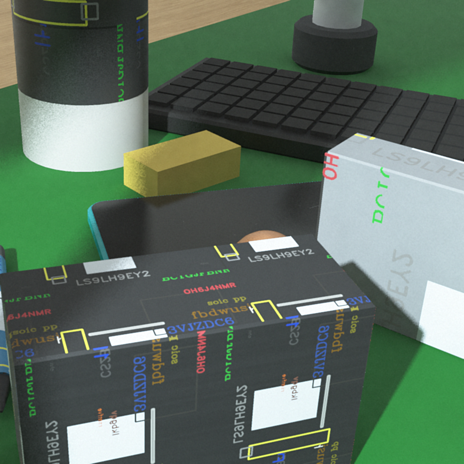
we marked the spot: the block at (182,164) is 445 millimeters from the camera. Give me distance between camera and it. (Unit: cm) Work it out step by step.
Distance ≈ 44.5 cm (given)
So the depth is 44.5 cm.
